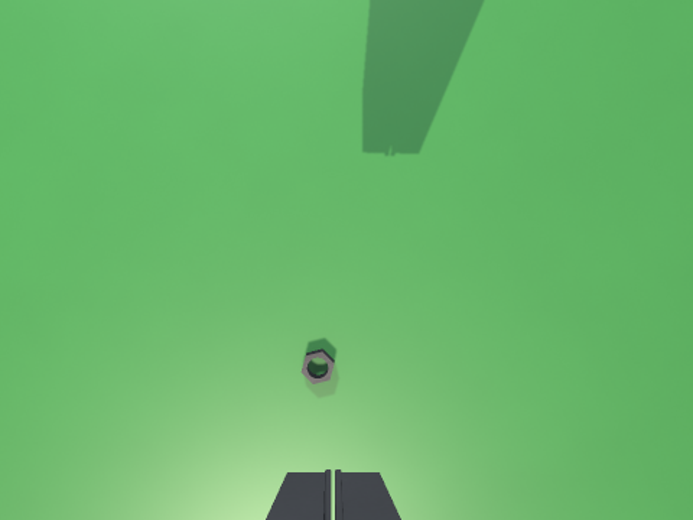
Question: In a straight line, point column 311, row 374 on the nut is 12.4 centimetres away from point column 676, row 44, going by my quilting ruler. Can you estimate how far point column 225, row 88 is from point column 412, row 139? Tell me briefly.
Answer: I get 4.9 centimetres.

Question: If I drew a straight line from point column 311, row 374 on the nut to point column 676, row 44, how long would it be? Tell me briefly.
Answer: Straight line: 12.4 centimetres.

